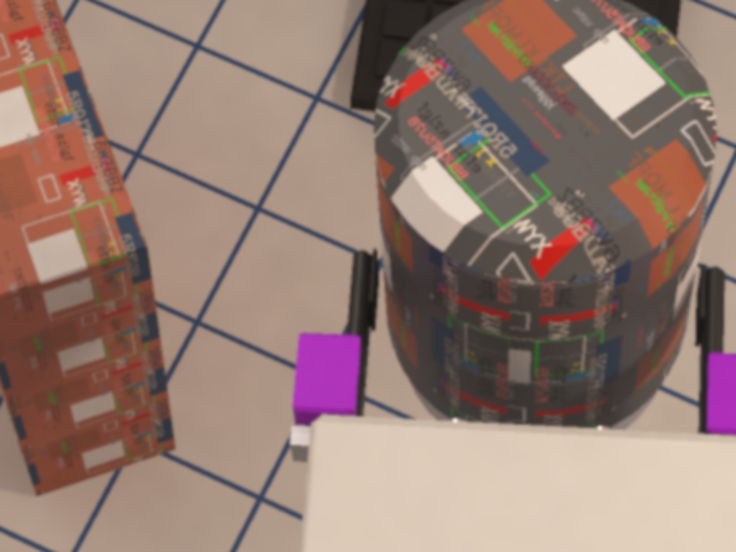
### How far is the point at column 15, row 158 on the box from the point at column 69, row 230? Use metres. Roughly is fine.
0.03m

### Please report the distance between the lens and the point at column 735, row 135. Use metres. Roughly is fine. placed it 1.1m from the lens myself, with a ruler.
1.1m

